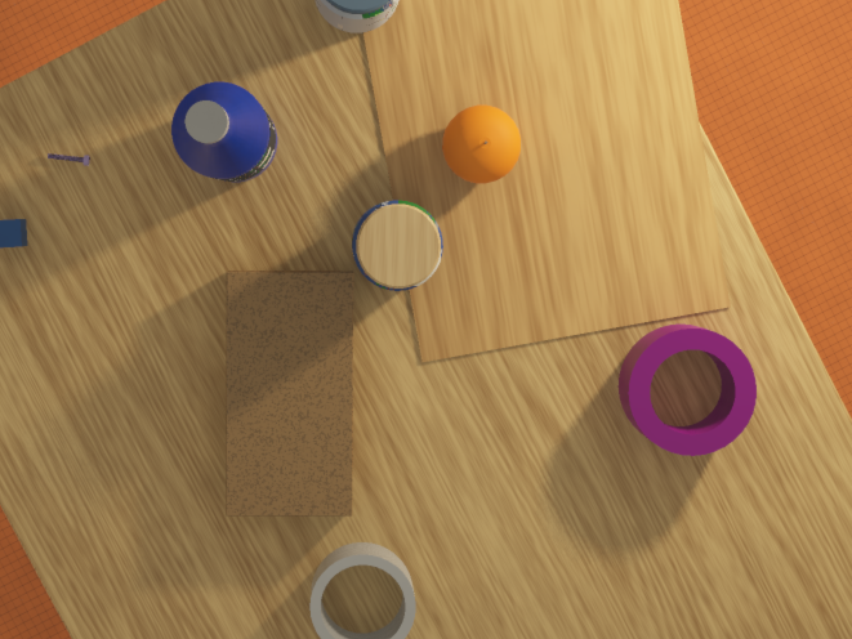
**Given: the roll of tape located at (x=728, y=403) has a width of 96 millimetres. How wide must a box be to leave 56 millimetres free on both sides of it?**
208 millimetres

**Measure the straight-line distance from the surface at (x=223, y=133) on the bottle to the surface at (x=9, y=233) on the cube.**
283 millimetres

